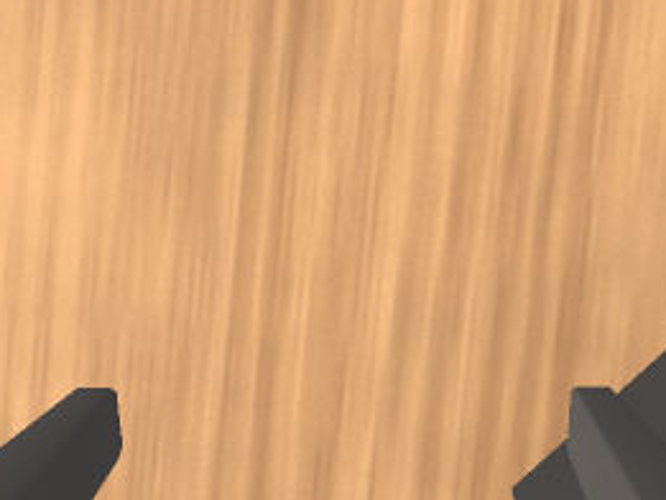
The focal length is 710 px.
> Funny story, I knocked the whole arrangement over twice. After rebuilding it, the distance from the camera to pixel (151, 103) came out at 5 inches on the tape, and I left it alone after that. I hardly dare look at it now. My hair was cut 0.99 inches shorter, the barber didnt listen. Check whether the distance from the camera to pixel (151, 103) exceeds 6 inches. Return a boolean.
False
